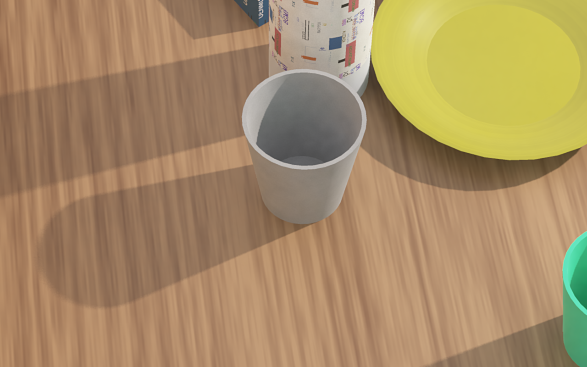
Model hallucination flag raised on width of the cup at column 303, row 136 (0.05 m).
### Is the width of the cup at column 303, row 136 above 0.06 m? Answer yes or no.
yes

